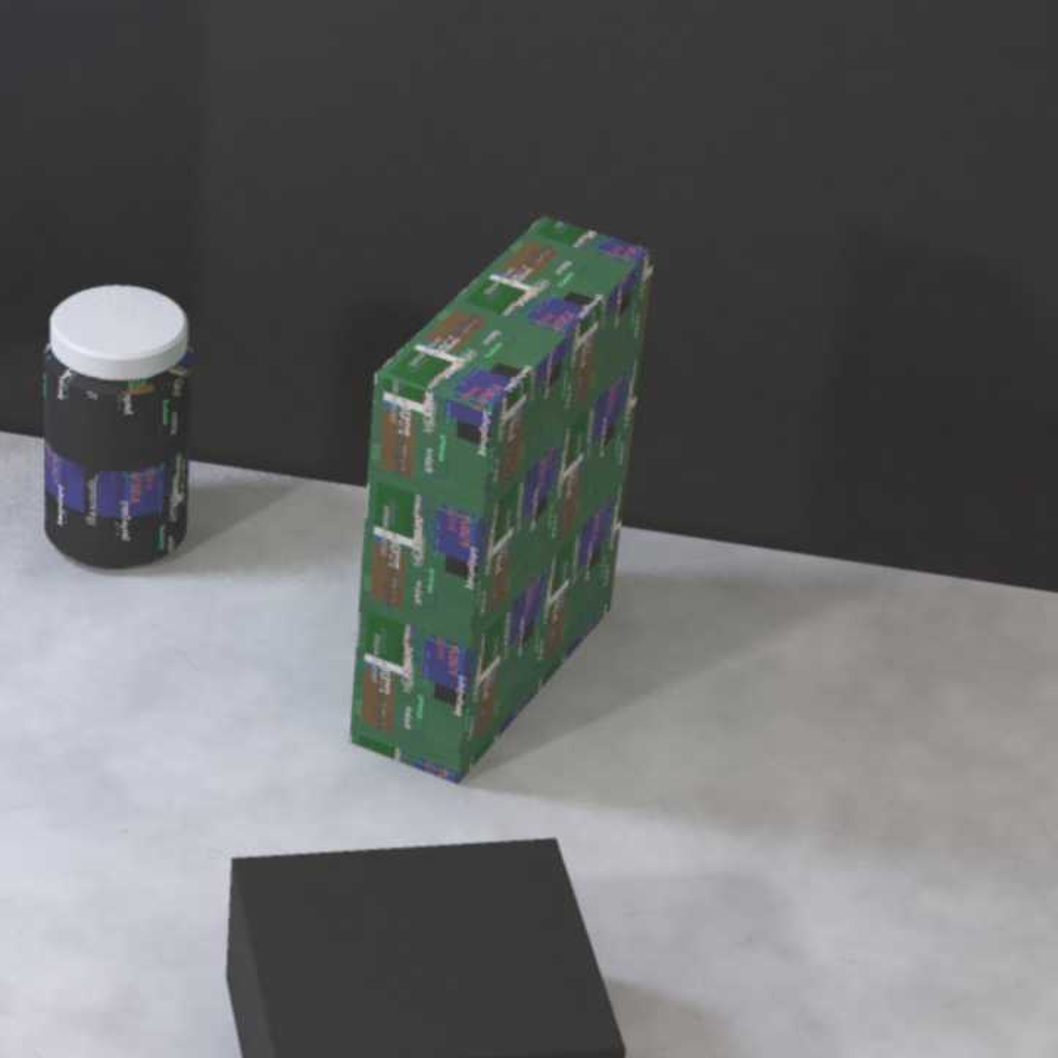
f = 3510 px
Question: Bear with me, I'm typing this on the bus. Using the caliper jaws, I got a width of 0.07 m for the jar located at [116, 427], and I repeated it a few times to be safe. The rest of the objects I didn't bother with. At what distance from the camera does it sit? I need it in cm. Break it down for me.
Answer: Physical span = 7.0 cm (from the question)
Edge pixels: (44, 427), (189, 427)
Apparent span = 189 − 44 = 145 px
Distance = focal length × physical span / apparent span = 3510 × 7.0 / 145 = 169.4 cm
